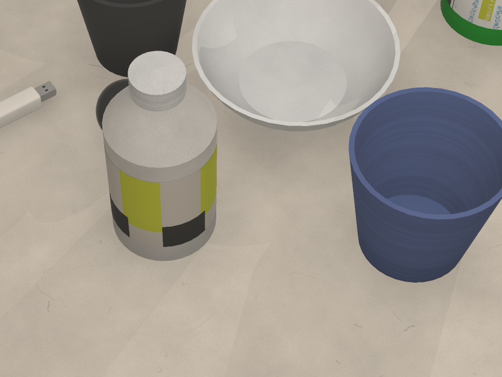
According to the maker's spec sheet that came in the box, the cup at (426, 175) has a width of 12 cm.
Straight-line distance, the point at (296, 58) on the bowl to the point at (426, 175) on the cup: 18.3 cm.
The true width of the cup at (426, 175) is 12 cm.
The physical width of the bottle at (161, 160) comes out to 8.4 cm.
